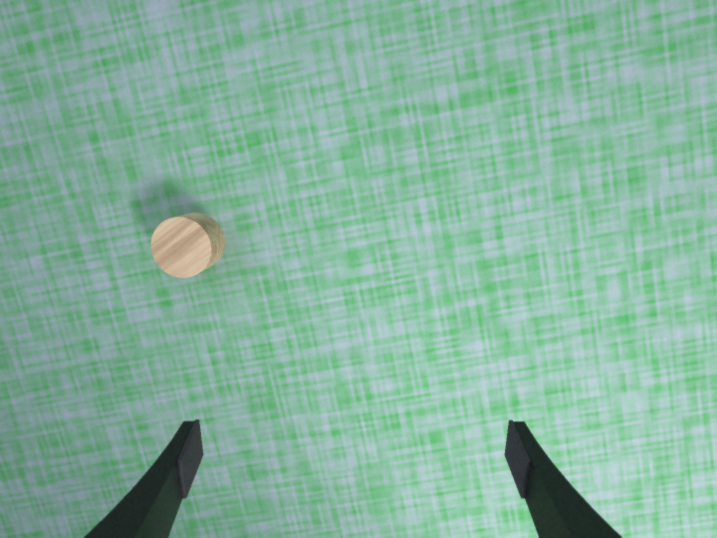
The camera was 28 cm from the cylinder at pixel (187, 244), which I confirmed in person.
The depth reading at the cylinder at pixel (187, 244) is 28 cm.
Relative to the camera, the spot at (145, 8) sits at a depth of 28.2 cm.
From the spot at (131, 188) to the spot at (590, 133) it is 25.2 cm.
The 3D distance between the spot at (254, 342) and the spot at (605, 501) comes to 23.2 cm.
